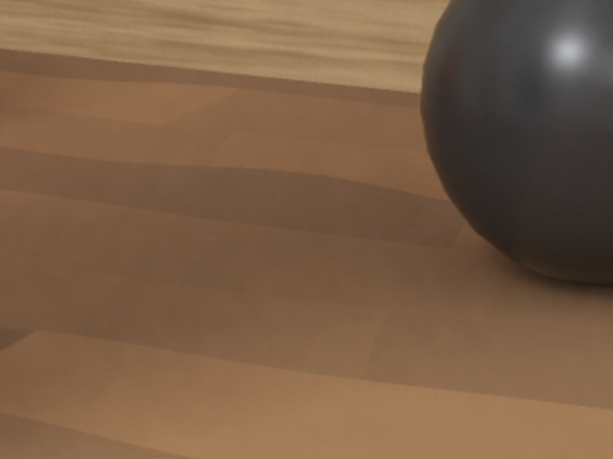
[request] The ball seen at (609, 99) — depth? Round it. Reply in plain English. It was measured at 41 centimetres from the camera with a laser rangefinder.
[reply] Measured from the camera, the ball seen at (609, 99) is 41 centimetres away.
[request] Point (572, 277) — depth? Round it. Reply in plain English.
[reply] The camera sees point (572, 277) at a depth of 44 centimetres.
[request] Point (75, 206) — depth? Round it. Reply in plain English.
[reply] The distance between the lens and point (75, 206) is 48 centimetres.
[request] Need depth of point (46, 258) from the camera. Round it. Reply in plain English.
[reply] Point (46, 258) has a depth from the camera of 45 centimetres.
